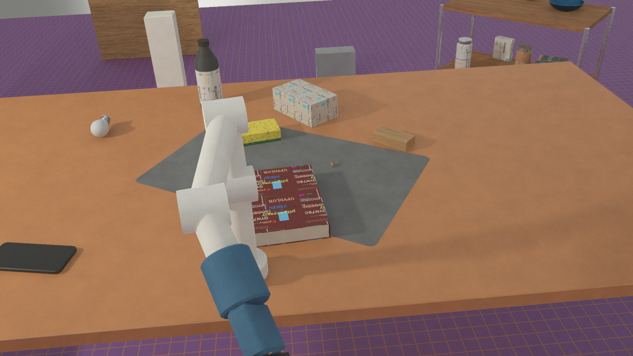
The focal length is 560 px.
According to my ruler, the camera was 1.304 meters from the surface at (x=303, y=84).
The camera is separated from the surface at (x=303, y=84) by 1.304 meters.
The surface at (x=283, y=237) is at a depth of 0.888 meters.
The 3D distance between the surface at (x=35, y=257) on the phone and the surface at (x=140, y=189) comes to 0.228 meters.
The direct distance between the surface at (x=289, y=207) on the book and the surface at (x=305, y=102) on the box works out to 0.358 meters.
